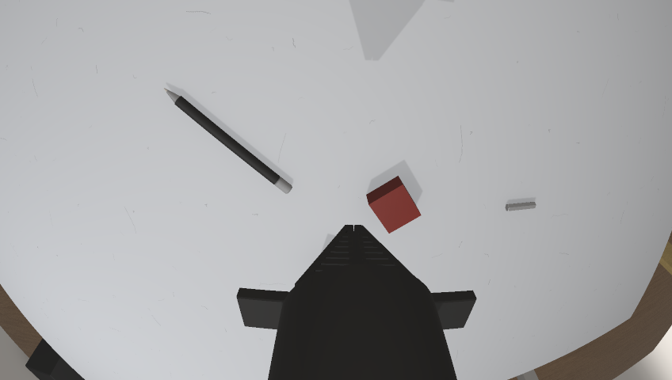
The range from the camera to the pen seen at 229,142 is 24.4 cm.
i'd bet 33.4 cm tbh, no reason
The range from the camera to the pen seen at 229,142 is 24.4 cm.
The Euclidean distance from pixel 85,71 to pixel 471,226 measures 43.1 cm.
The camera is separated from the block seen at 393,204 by 26.2 cm.
